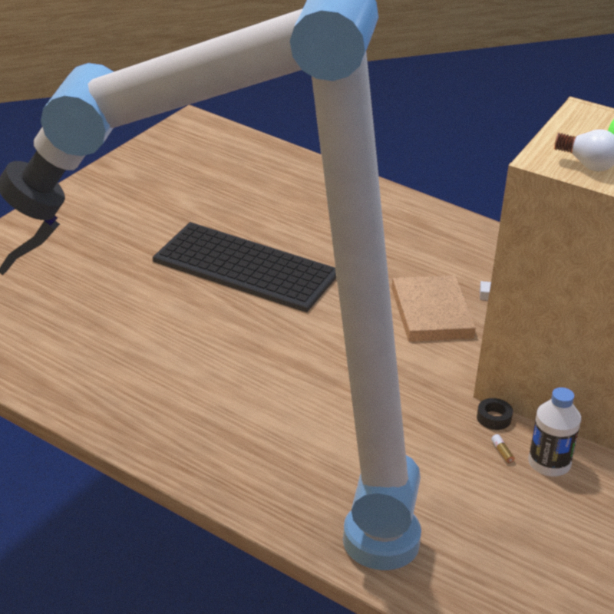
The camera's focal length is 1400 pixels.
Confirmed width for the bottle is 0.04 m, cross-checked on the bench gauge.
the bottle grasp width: 0.04 m
